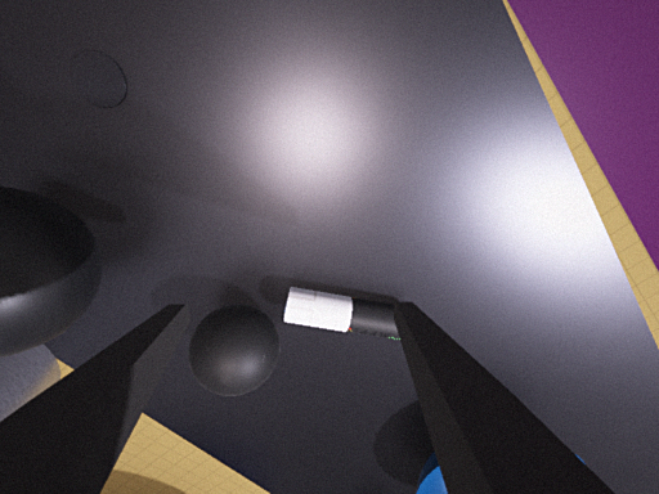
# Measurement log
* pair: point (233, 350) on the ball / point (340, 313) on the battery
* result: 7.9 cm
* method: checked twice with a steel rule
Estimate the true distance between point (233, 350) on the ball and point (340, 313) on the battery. The Euclidean distance from point (233, 350) on the ball to point (340, 313) on the battery measures 7.9 cm.
